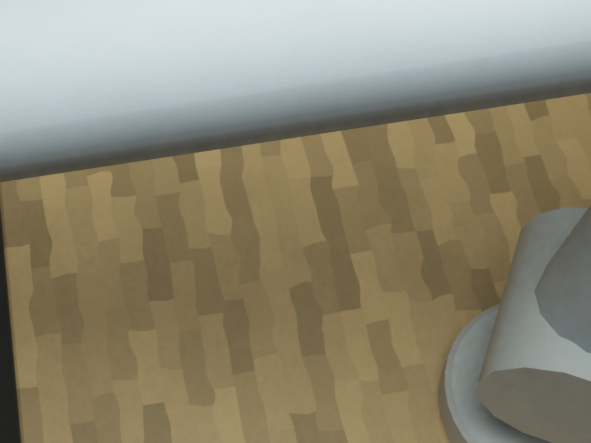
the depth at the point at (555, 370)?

66.4 centimetres

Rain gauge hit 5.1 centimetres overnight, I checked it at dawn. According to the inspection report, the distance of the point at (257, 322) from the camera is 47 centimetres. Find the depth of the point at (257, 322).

47 centimetres

